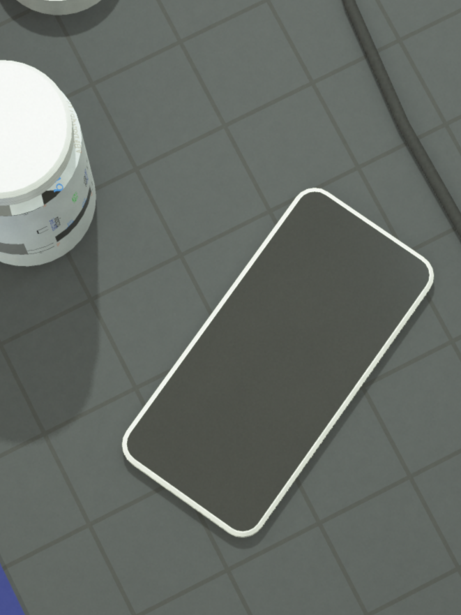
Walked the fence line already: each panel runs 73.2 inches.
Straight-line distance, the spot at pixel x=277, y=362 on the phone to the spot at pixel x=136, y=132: 5 inches.
